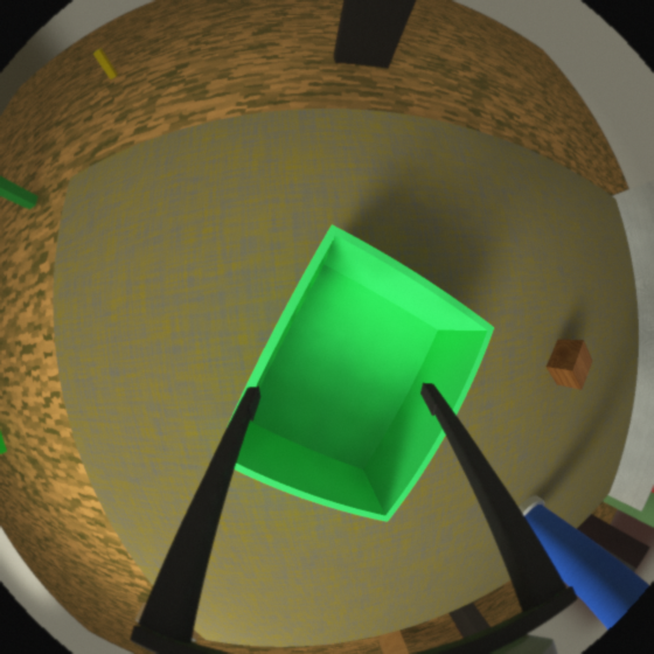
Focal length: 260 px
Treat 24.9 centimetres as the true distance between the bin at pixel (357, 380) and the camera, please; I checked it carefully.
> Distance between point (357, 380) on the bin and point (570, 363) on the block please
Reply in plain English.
30.8 centimetres
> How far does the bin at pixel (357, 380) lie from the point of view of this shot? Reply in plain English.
24.9 centimetres from the camera.
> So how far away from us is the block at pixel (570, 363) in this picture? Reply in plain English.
Depth: 24.1 centimetres.
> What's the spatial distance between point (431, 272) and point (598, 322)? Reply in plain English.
43.2 centimetres
